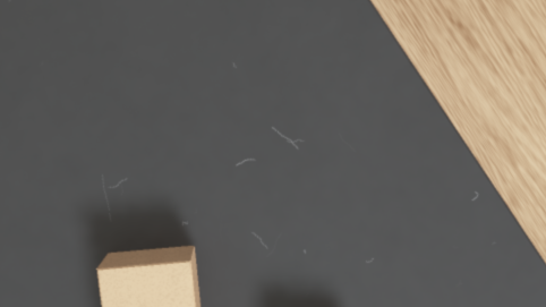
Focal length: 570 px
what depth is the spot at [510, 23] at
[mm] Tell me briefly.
Somewhere near 1153 mm.
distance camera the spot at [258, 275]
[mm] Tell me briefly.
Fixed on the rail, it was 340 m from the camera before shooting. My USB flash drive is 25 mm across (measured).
340 m can't be right. It looks like about 342 mm.
